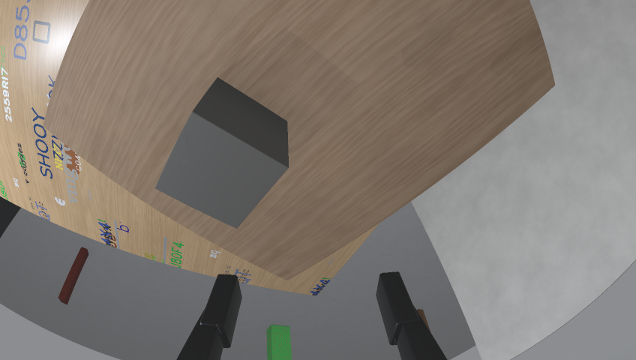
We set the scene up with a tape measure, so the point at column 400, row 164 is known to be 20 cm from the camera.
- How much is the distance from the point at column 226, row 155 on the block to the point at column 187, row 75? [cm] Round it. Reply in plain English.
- The 3D distance between the point at column 226, row 155 on the block and the point at column 187, row 75 comes to 7 cm.
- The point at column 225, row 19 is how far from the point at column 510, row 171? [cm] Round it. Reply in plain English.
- The Euclidean distance from the point at column 510, row 171 to the point at column 225, row 19 measures 47 cm.
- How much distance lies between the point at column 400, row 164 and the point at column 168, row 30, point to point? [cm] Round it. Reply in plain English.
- Straight-line distance, the point at column 400, row 164 to the point at column 168, row 30: 18 cm.
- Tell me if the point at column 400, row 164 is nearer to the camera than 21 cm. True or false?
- true
